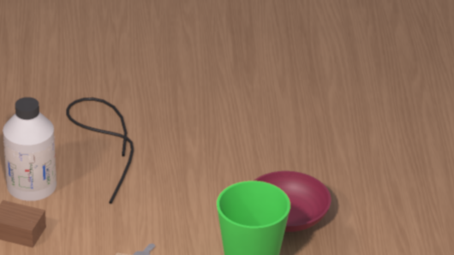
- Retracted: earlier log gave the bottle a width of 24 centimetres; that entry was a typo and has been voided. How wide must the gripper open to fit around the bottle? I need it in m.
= 0.06
